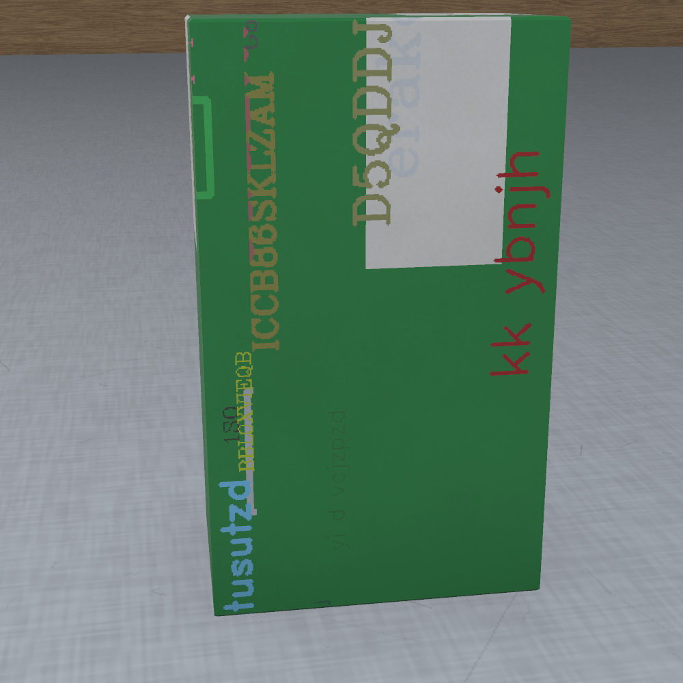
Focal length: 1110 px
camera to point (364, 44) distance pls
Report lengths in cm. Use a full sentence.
The range from the camera to point (364, 44) is 26.5cm.
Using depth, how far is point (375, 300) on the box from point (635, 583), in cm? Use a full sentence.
As the crow flies, point (375, 300) on the box to point (635, 583) is 11.6cm.
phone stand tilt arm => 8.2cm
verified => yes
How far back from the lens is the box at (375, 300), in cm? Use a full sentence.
Seen from the camera, the box at (375, 300) lies at a depth of 28.4cm.
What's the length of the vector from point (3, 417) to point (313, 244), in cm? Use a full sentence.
Measured in 3D, the distance from point (3, 417) to point (313, 244) is 22.2cm.
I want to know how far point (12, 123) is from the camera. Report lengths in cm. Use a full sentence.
Point (12, 123) is at a depth of 149.3cm.
